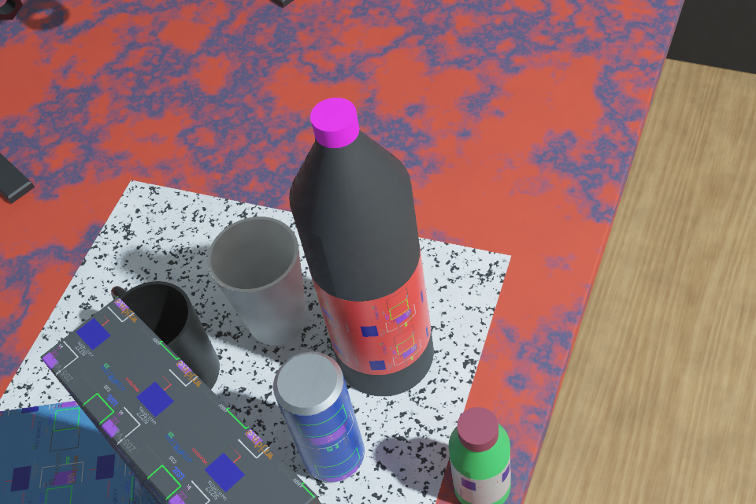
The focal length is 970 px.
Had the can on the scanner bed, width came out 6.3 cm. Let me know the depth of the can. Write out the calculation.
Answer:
Physical size = 6.3 cm (as stated)
Opposite edges: (288, 427), (352, 406)
Apparent size = √((352 - 288)² + (427 - 406)²) = 67 px
Depth = focal length · physical size / apparent size = 970 · 6.3 / 67 = 91.2 cm
